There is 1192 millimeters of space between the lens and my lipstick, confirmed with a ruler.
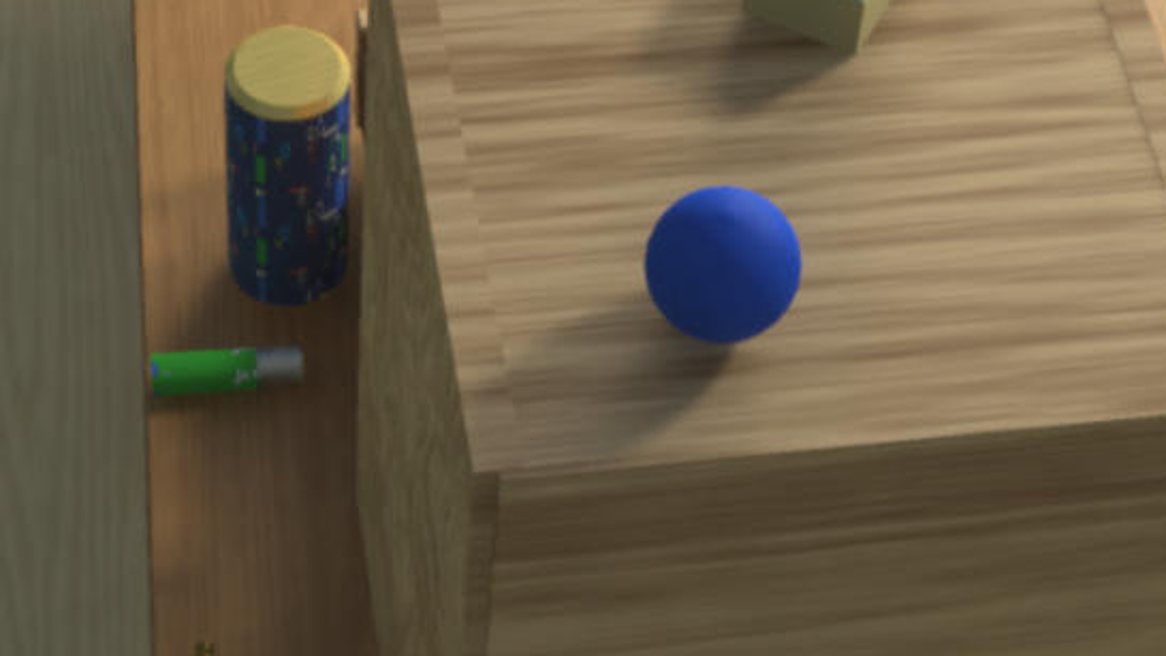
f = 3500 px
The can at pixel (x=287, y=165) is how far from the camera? 1481 millimeters, roughly.
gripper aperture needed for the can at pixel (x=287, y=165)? That'd be about 51 millimeters.
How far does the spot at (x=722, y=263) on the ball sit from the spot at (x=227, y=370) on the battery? Close to 496 millimeters.
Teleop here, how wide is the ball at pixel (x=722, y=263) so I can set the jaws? I'd estimate 48 millimeters.
